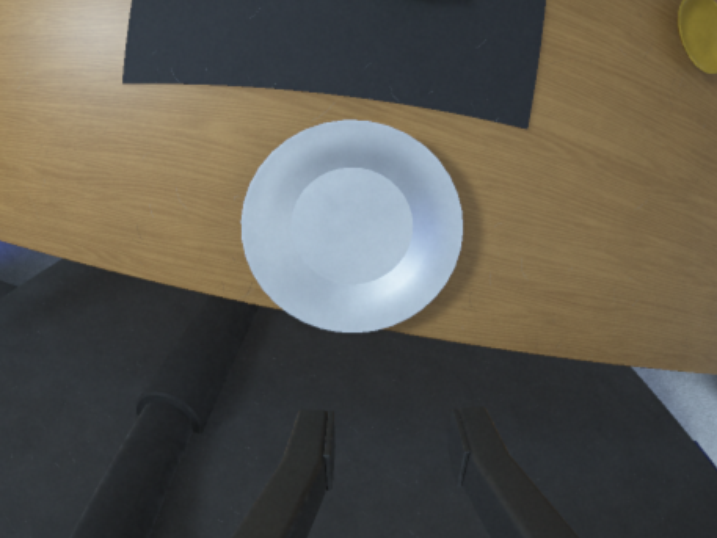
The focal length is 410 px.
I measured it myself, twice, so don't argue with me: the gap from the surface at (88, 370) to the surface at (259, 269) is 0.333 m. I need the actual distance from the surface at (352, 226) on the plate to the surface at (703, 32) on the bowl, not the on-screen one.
I get 0.445 m.
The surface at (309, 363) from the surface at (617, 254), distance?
0.46 m
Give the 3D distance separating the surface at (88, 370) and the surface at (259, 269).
I get 0.333 m.
